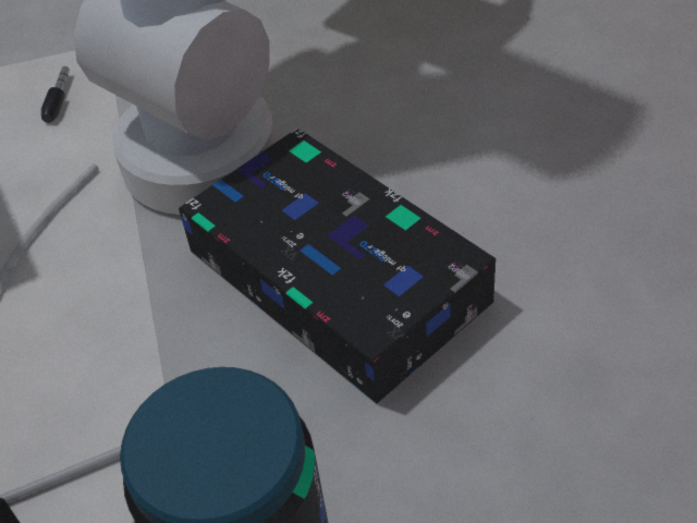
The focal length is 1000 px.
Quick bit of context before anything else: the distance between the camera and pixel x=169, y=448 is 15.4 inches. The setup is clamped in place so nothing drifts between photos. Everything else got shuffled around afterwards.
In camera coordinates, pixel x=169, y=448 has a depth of 15.4 inches.
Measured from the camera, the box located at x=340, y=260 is 22.3 inches away.
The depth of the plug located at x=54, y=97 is 28.8 inches.
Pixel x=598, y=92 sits 27.9 inches from the camera.
